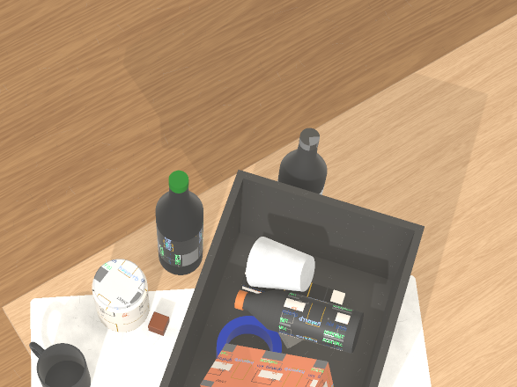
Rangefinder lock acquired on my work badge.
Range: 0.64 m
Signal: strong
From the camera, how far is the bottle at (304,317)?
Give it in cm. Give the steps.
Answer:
Actual size: about 6.5 cm
Opposite edges: (292, 336), (303, 296)
Size in pixels = sqrt((303 - 292)^2 + (336 - 296)^2) = 41 px
Focal length: about 1200 px
Depth = focal length * actual size / size in pixels = 1200 * 6.5 / 41 = 190.2 cm
